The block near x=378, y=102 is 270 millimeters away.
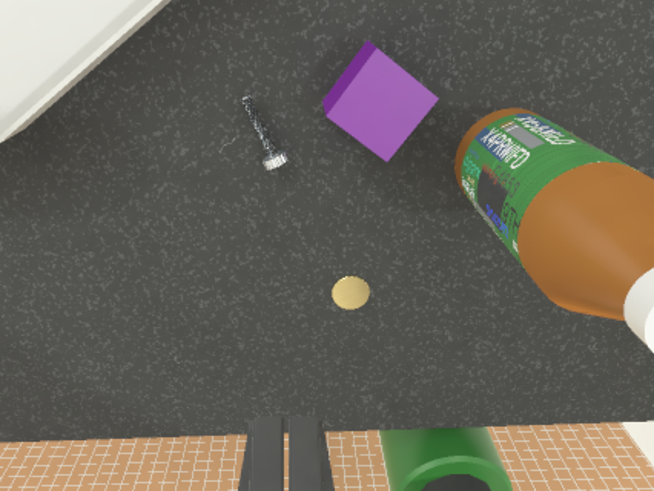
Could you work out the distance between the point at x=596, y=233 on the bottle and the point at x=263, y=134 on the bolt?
167 millimeters
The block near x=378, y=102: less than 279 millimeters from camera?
yes
